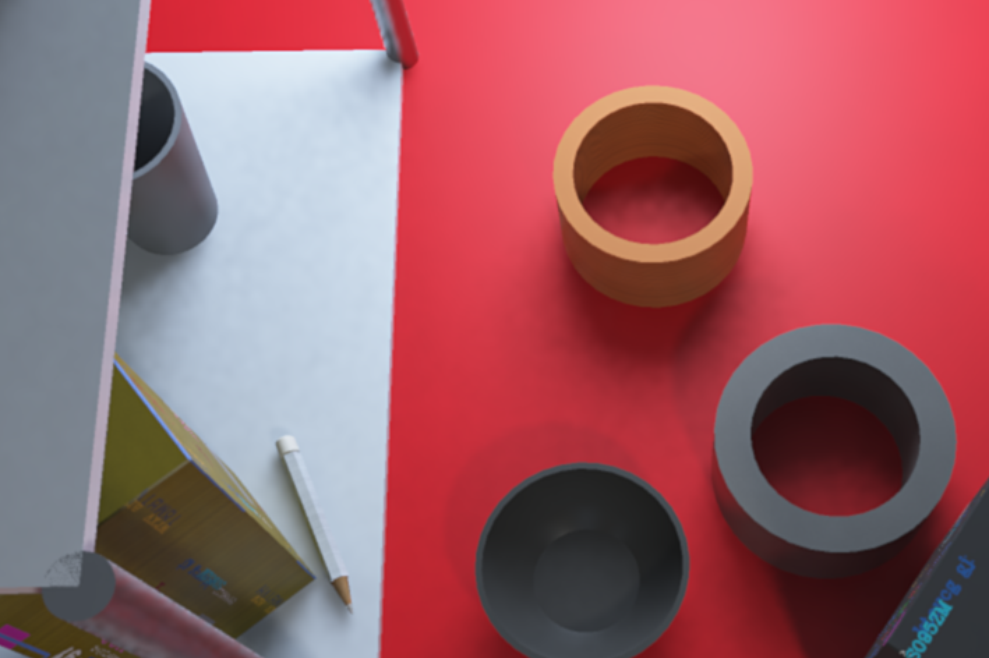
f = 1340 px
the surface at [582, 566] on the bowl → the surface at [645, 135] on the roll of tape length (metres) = 0.221
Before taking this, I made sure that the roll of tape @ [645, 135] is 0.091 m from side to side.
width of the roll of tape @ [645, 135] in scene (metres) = 0.091
